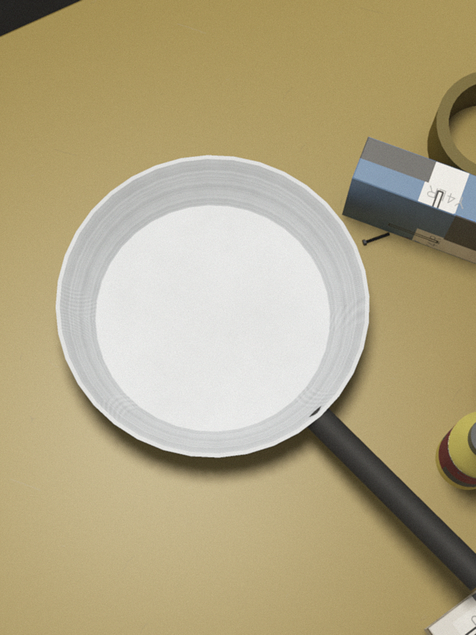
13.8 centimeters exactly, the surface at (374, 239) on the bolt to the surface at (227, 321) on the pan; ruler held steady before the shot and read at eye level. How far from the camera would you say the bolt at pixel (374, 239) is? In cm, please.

109.1 cm

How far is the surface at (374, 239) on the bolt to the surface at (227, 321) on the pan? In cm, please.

13.8 cm

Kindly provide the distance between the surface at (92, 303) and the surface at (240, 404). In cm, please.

14.2 cm

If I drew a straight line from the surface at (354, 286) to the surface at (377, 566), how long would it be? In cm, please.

21.5 cm

